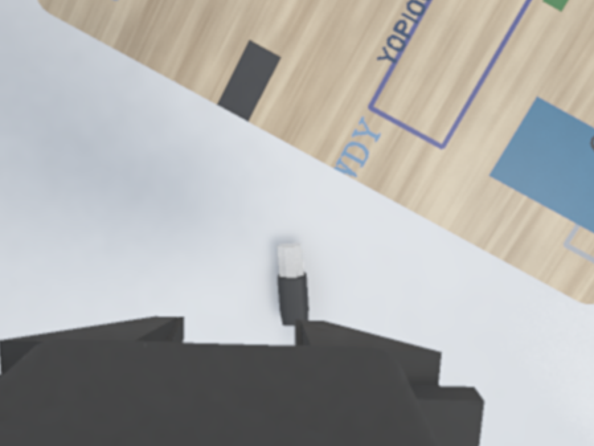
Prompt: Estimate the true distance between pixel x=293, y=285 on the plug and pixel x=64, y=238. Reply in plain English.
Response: I get 5 inches.

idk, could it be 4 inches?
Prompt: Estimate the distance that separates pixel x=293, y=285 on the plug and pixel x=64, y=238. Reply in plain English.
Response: They're about 5 inches apart.

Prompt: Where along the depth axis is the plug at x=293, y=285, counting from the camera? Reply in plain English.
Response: The plug at x=293, y=285 sits about 9 inches away.

